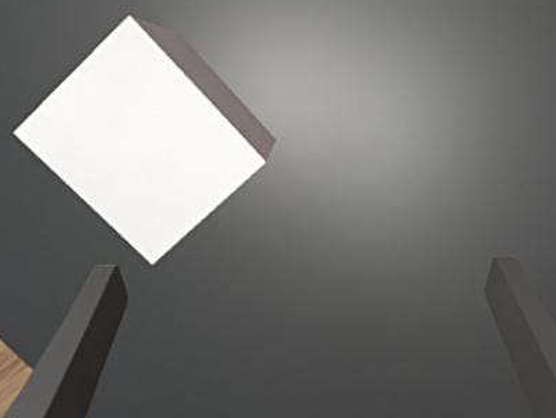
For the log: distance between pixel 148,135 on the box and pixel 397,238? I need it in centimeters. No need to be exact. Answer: 19
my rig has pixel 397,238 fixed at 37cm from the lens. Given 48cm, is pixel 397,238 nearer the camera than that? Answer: Yes.
